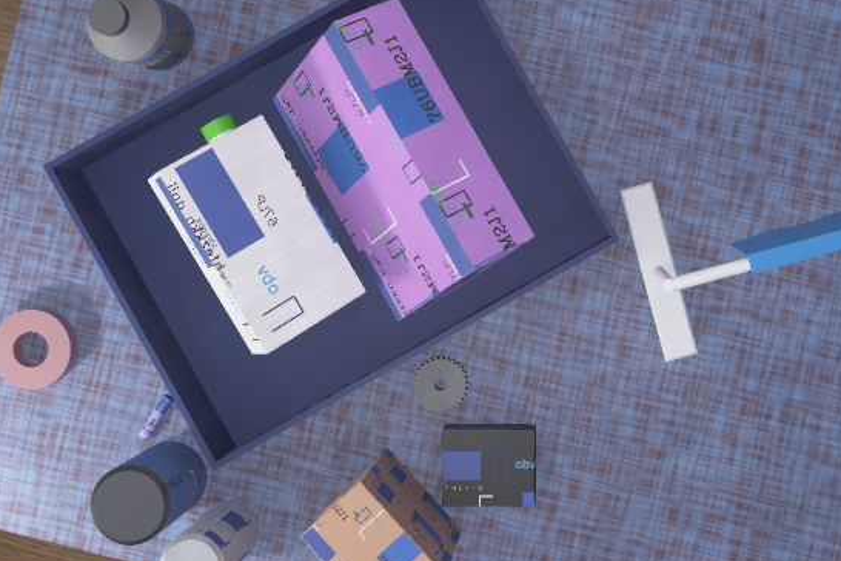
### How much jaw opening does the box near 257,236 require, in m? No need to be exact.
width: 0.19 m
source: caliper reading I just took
0.19 m.

